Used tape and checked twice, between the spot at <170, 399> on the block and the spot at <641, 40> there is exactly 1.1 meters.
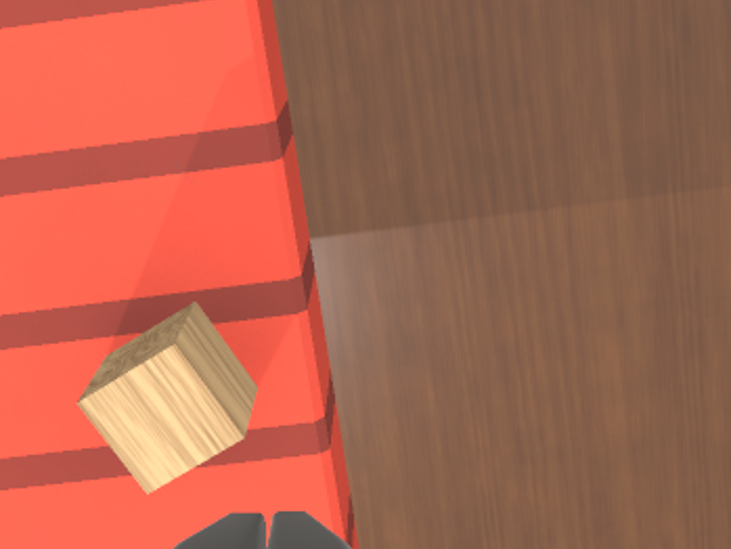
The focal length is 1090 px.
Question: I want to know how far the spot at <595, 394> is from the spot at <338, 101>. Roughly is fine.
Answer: 0.49 meters

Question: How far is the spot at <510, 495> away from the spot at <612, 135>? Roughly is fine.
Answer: 0.49 meters

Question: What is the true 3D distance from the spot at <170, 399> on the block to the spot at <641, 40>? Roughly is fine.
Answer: 1.1 meters

